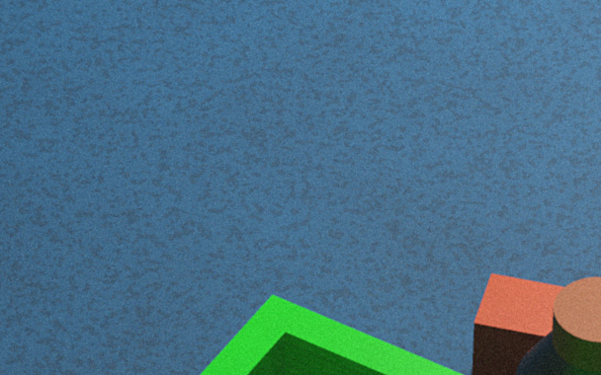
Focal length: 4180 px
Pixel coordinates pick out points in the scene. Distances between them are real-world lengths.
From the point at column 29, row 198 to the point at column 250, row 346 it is 0.3 meters.
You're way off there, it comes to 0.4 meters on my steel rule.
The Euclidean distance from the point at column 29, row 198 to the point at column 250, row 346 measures 0.4 meters.
